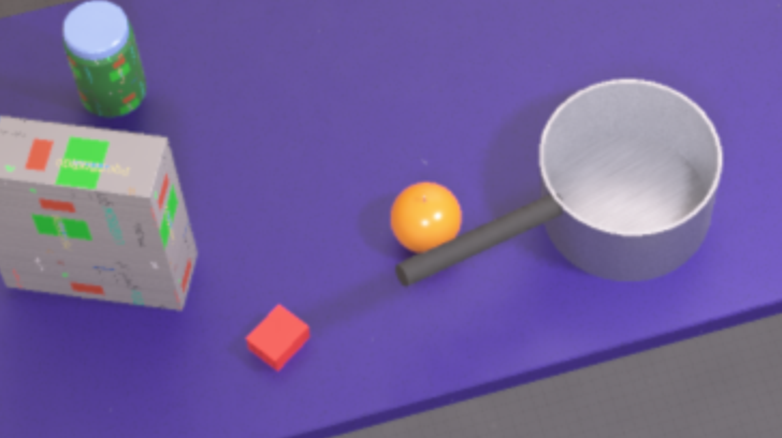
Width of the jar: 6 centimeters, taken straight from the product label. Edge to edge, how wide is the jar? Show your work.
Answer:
True size ≈ 6.0 cm (as stated)
There's nothing to calculate: the width is 6.0 cm.
